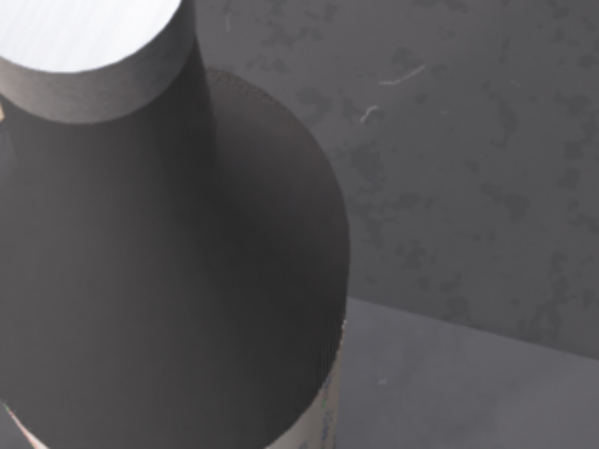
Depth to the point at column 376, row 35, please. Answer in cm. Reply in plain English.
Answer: The camera depth at the point at column 376, row 35 is 54.7 cm.
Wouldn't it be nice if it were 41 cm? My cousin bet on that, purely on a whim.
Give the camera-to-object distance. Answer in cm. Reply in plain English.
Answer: The camera is separated from the point at column 376, row 35 by 54.7 cm.
